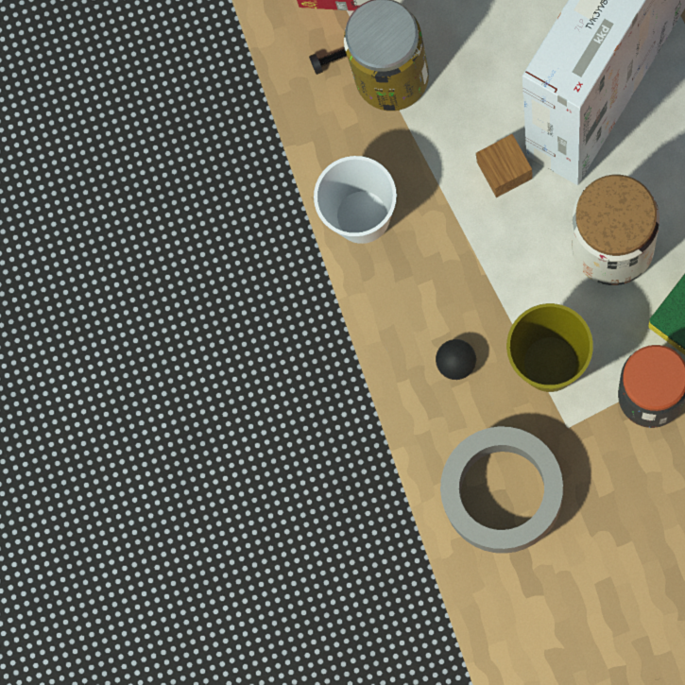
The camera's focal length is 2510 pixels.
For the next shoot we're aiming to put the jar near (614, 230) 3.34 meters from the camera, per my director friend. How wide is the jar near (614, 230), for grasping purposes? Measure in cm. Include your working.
Distance ~ 217.8 cm
Edge pixels: (572, 230), (658, 230)
Apparent size = 658 - 572 = 86 px
Actual size = distance * apparent size / focal length = 217.8 * 86 / 2510 = 7.5 cm
